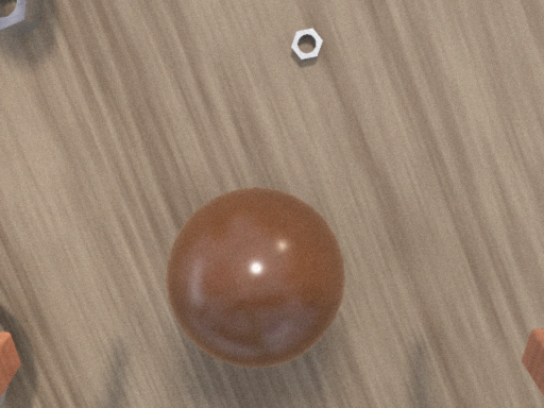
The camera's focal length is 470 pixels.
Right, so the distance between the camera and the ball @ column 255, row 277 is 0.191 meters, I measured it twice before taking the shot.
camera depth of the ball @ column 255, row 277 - 0.191 meters
